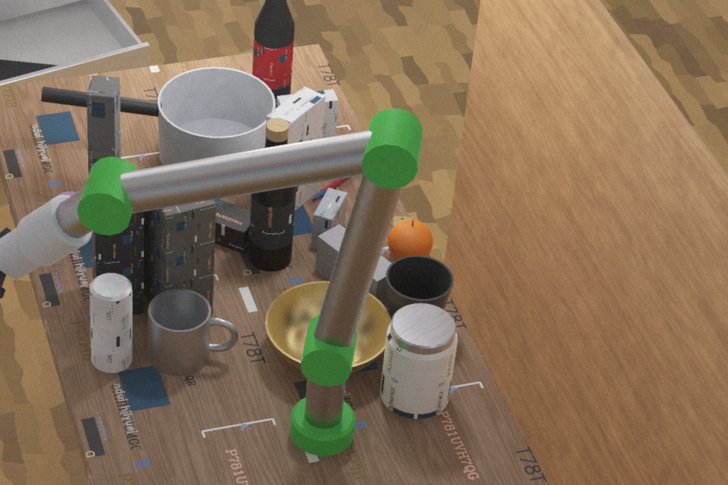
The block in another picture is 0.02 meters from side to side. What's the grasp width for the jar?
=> 0.09 meters
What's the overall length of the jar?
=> 0.15 meters
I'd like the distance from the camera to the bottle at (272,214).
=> 2.58 meters
